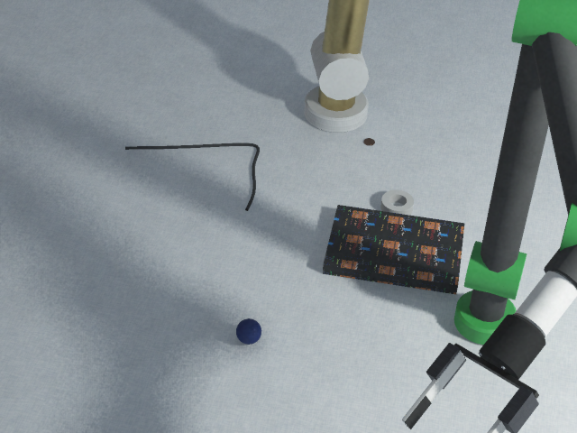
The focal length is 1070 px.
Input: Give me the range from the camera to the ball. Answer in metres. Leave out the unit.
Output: 1.6
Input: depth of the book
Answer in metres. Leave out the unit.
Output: 1.8
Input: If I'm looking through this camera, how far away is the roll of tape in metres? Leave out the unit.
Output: 1.9
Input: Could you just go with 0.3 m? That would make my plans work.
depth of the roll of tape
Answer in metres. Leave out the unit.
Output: 1.9
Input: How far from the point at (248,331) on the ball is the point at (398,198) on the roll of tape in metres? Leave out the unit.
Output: 0.4
